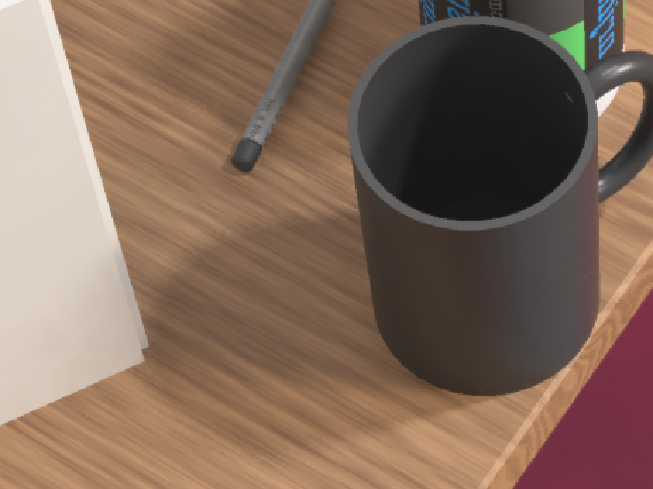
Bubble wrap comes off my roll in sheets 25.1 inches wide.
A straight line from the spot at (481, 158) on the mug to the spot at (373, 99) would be 3.1 inches long.
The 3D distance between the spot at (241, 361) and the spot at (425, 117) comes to 4.2 inches.
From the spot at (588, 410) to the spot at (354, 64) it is 35.1 inches.
